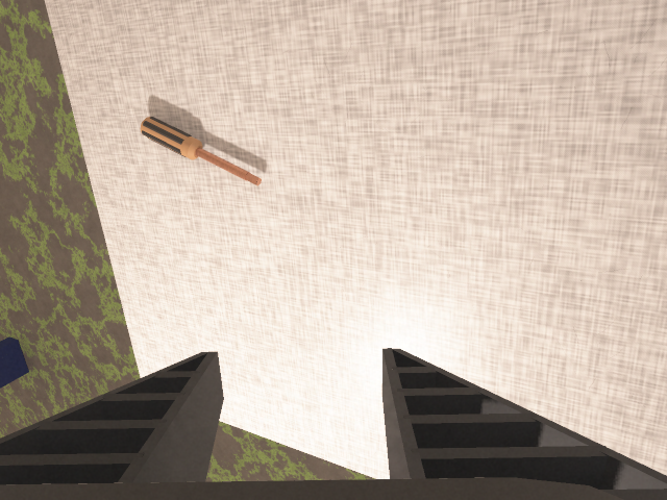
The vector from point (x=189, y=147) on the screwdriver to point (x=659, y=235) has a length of 296 mm.
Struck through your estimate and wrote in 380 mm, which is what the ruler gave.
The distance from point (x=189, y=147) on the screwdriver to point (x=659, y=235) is 380 mm.
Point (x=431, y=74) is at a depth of 365 mm.
